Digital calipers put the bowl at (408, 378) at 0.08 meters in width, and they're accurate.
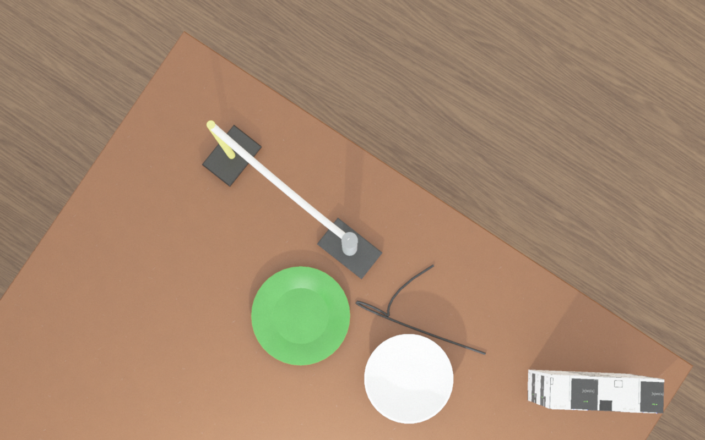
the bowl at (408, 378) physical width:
0.08 meters.
